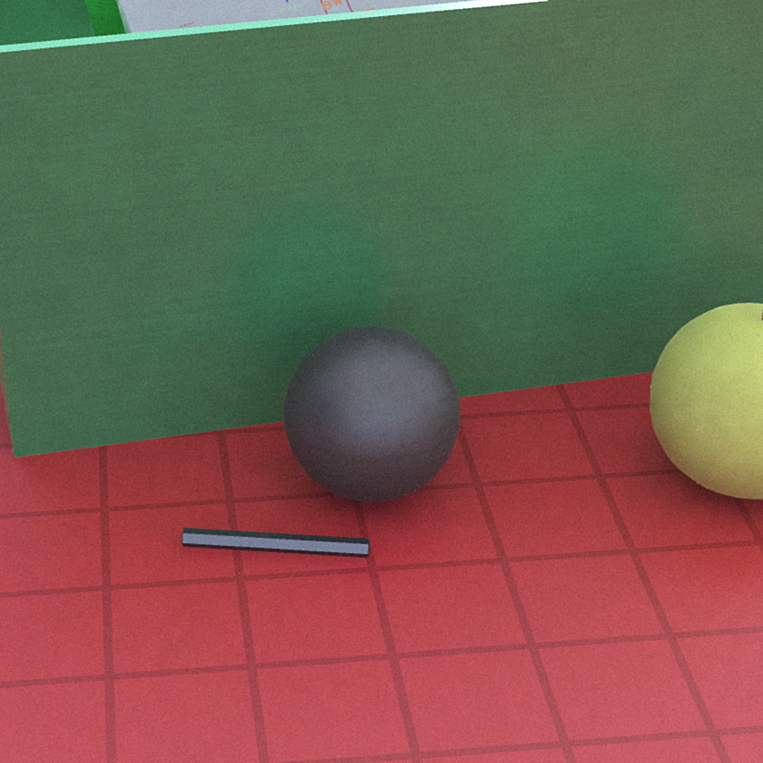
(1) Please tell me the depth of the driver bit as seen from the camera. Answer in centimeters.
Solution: 65.4
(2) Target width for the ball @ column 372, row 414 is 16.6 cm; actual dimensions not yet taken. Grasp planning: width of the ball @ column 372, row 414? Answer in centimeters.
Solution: 6.5
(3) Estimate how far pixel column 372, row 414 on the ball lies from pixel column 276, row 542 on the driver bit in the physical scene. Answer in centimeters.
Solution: 6
